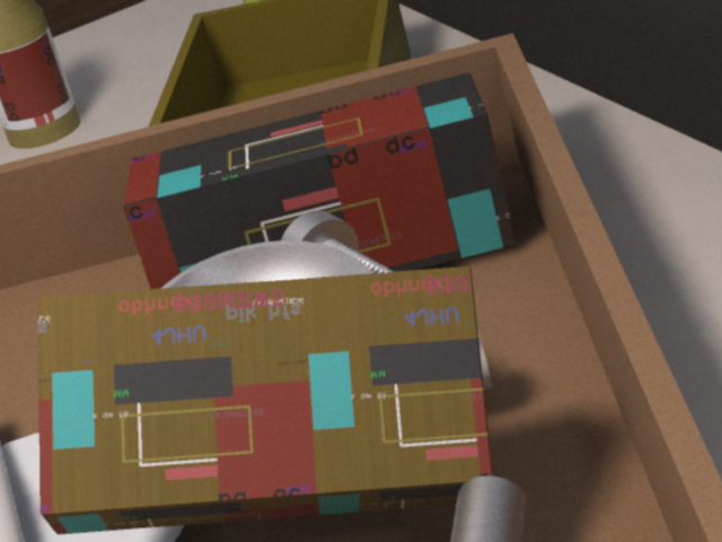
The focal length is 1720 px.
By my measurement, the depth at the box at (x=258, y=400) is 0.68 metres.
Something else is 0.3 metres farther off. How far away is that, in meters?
0.98 metres

